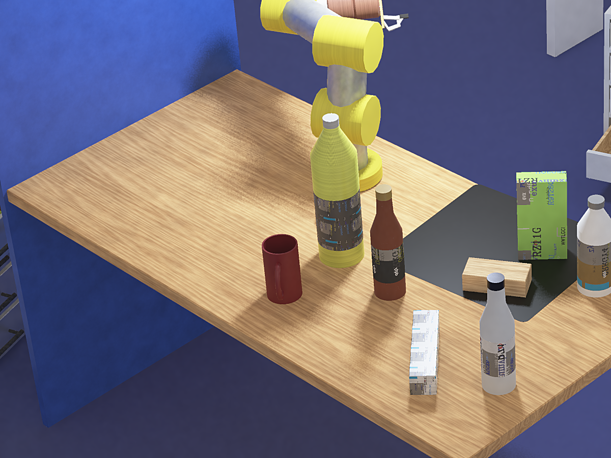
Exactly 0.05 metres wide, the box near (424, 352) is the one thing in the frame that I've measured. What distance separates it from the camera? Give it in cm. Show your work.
True size = 5.0 cm, as given
Edge pixels: (411, 351), (438, 353)
Size in the image = √((438 − 411)² + (353 − 351)²) = 27 px
Focal length ≈ 2010 px
Depth = focal length × true size / size in the image = 2010 × 5.0 / 27 = 372.2 cm
